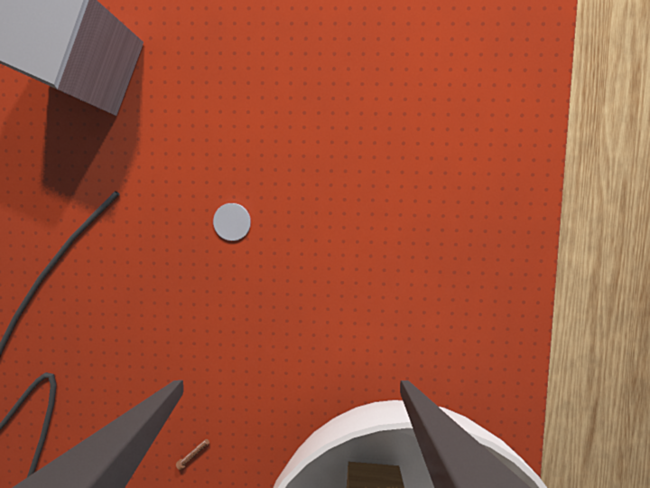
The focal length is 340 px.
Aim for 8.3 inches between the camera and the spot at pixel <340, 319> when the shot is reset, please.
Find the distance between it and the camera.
The depth is 9.5 inches.
